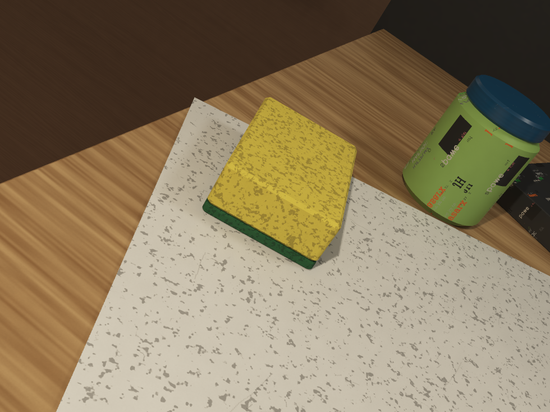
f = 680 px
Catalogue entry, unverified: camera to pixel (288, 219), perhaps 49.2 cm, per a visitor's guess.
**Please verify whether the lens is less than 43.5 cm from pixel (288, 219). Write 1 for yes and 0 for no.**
1

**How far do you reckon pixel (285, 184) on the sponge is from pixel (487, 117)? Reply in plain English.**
Straight-line distance, pixel (285, 184) on the sponge to pixel (487, 117): 18.8 cm.

